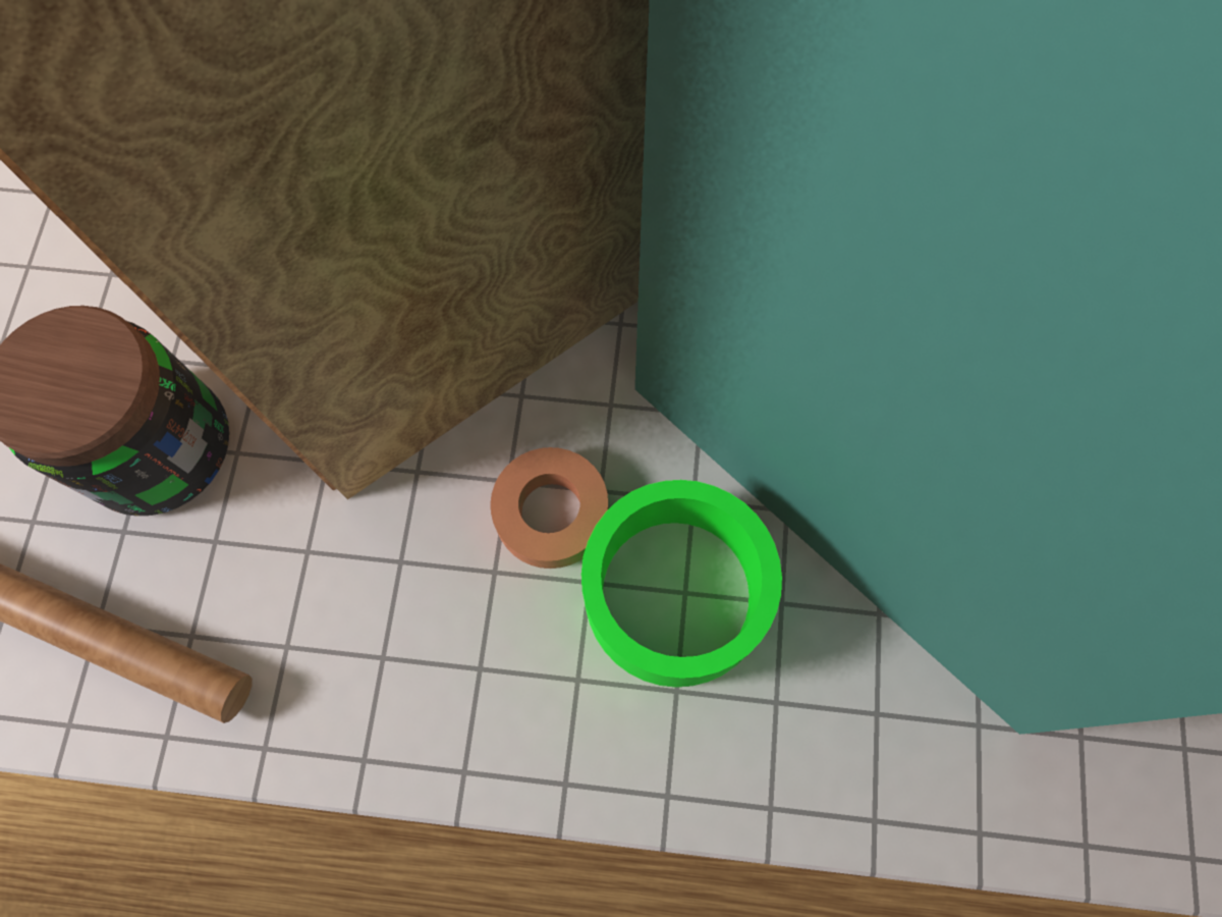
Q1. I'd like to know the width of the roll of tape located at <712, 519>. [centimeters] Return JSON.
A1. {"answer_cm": 9.7}

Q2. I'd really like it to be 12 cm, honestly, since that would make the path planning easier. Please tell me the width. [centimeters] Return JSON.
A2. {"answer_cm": 9.7}

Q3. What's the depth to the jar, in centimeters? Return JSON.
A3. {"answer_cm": 42.6}

